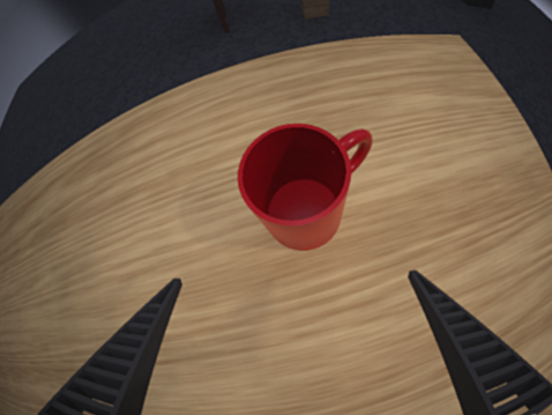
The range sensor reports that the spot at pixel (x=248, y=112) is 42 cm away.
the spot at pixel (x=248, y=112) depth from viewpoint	42 cm
